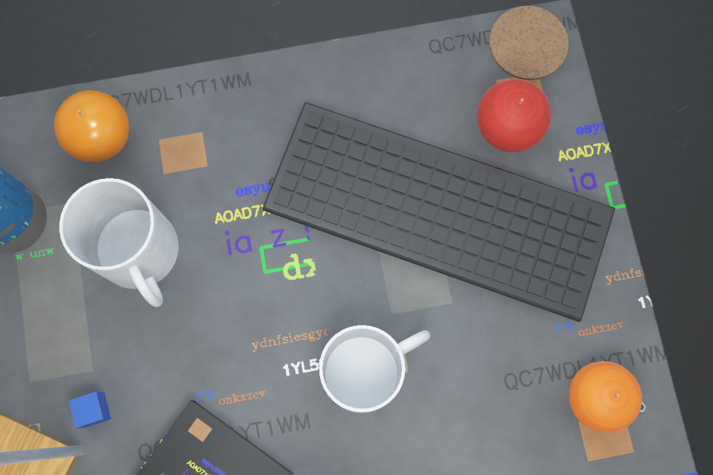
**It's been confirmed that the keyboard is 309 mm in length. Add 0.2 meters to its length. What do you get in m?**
It works out to 0.509 meters.

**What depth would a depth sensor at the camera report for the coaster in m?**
0.822 meters.

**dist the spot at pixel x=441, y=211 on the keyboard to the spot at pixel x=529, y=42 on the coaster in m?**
It comes to 0.197 meters.

